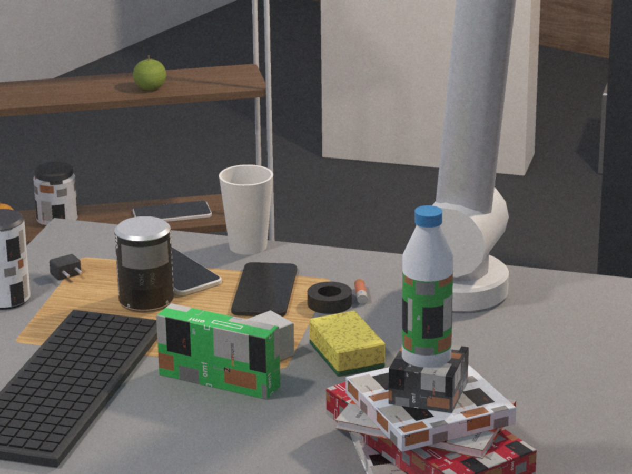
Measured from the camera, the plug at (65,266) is 2.63m away.
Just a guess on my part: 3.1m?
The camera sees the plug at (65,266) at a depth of 2.63m.
